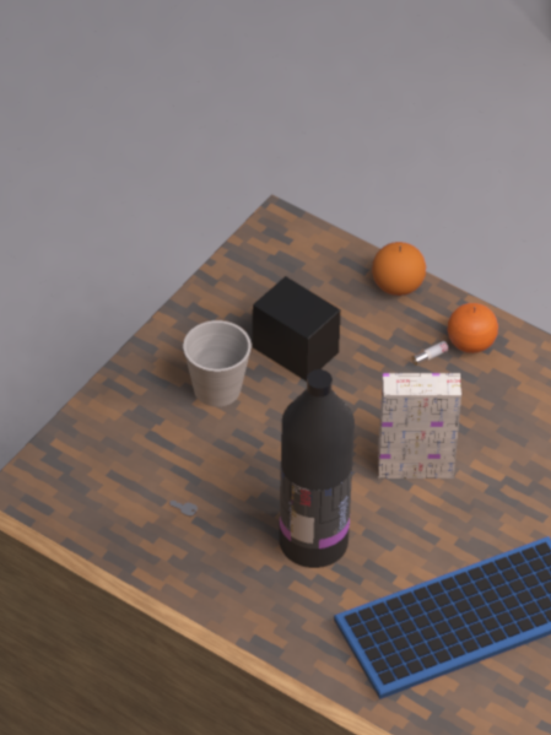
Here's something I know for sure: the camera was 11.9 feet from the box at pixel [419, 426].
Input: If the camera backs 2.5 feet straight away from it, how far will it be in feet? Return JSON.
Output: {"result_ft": 14.4}
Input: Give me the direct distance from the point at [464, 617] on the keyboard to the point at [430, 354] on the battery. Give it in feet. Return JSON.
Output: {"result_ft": 1.4}
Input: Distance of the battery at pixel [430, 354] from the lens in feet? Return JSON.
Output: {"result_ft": 12.6}
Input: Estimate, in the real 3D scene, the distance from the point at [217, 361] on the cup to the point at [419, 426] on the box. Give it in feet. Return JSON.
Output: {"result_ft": 1.1}
